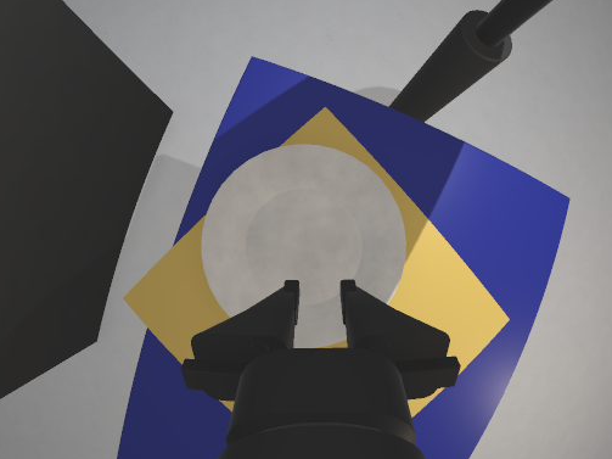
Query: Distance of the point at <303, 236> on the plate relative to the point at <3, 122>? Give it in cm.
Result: Roughly 50.5 cm.
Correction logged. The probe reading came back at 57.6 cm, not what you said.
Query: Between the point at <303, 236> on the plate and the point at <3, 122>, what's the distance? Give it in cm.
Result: Using the given value, 57.6 cm.
